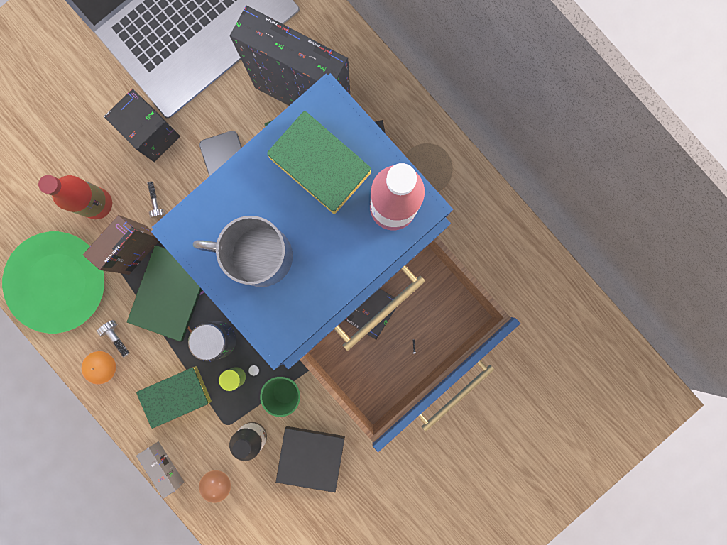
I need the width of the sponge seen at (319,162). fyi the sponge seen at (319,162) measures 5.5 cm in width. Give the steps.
Physical size ≈ 5.5 cm (given)
No estimate is needed, so the answer is 5.5 cm.
